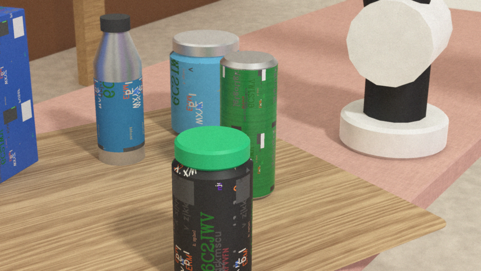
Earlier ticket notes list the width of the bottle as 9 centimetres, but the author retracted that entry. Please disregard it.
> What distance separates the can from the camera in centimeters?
68.4 cm.
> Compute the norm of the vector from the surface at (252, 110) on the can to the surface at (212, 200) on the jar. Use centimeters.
16.2 cm.
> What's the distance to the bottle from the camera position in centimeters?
76.9 cm.
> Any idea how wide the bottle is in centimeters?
4.9 cm.
